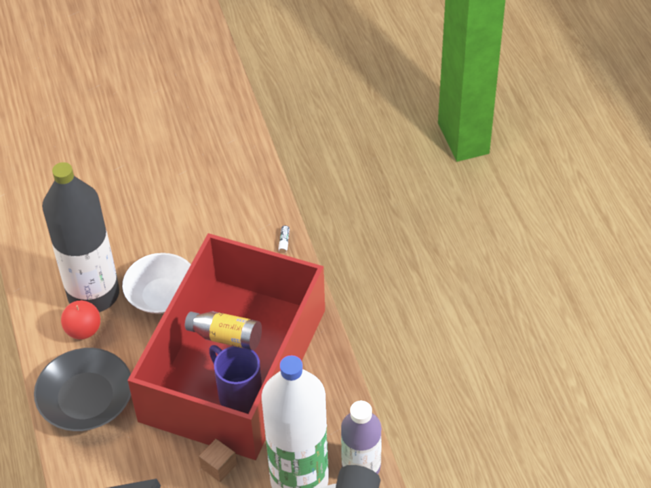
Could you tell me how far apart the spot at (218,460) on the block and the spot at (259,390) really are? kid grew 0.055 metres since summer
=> 0.14 metres.
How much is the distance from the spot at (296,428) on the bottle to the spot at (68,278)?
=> 0.54 metres.
